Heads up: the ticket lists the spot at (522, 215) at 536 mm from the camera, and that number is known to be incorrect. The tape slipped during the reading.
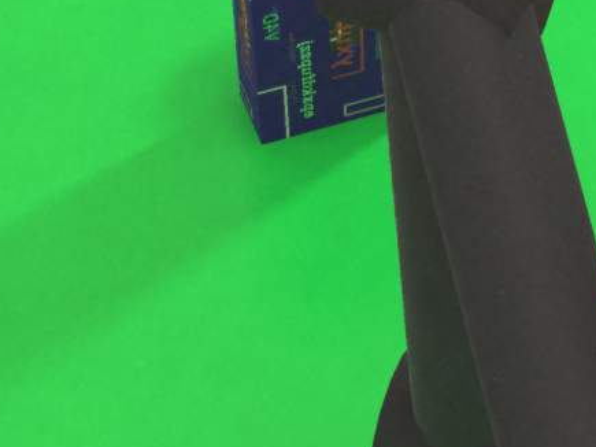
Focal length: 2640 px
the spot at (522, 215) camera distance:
778 mm
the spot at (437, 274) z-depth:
936 mm
